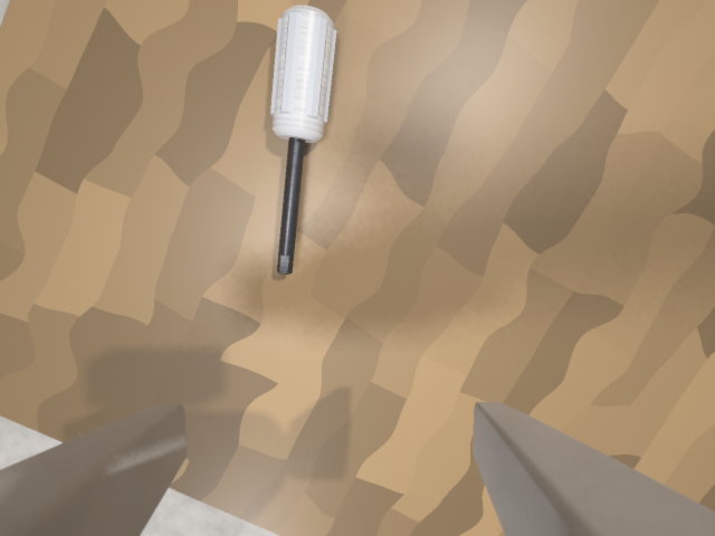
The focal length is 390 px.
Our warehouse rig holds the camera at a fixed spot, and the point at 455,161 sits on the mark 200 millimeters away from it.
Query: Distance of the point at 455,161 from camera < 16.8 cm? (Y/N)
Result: N
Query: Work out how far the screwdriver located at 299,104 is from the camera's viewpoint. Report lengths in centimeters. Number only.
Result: 17
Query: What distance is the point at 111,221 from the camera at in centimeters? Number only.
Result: 20
